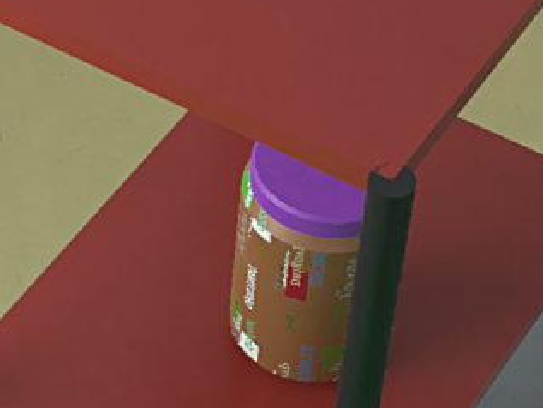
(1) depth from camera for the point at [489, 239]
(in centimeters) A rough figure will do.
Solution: 147 centimeters
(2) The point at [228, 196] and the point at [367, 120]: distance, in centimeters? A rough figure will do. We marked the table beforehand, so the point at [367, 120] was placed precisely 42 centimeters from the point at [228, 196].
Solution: 42 centimeters
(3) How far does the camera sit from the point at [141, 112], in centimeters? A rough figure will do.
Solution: 344 centimeters
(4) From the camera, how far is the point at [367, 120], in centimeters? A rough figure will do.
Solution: 116 centimeters
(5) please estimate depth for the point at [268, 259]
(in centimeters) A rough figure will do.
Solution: 141 centimeters
